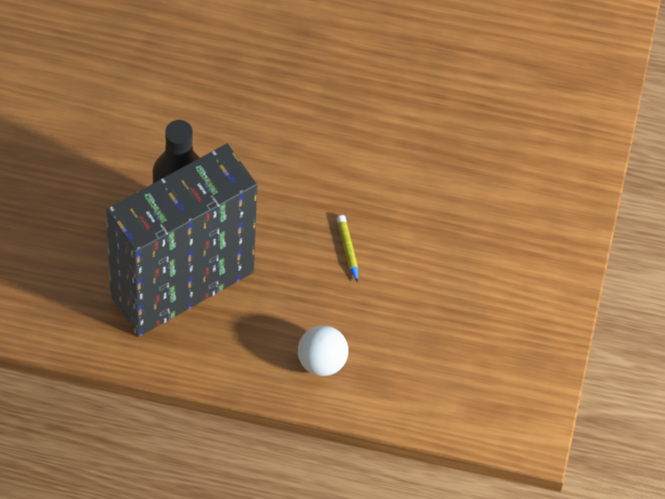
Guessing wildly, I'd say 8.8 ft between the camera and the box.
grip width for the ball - 0.2 ft.
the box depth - 10.8 ft.
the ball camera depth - 11.1 ft.
